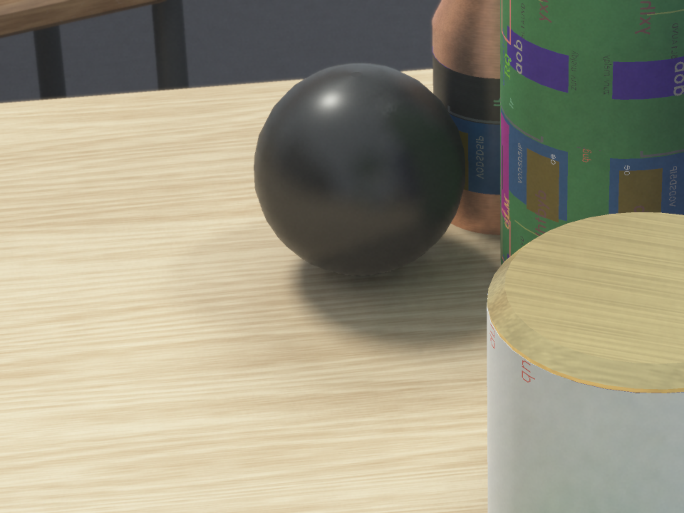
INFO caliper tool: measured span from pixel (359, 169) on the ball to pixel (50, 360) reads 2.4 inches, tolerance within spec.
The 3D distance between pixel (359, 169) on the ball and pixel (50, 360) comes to 2.4 inches.
